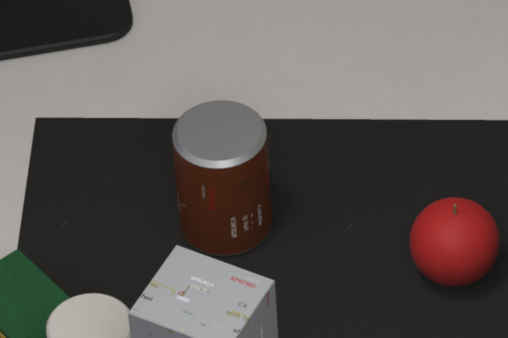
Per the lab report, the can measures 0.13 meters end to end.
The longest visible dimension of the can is 0.13 meters.
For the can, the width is 0.08 meters.
